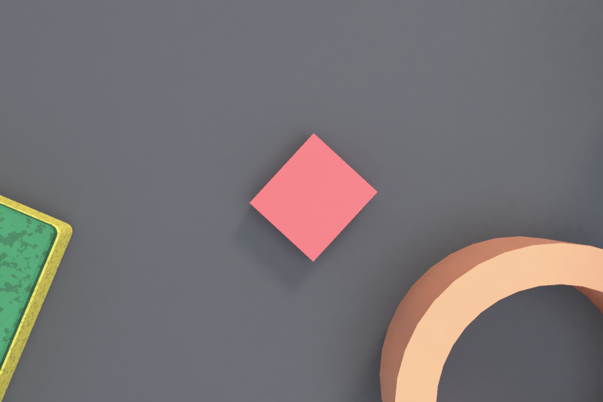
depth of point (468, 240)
about 0.301 m

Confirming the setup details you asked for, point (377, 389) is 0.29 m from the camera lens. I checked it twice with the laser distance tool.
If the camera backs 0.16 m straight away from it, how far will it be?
0.45 m

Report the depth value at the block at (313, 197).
about 0.275 m

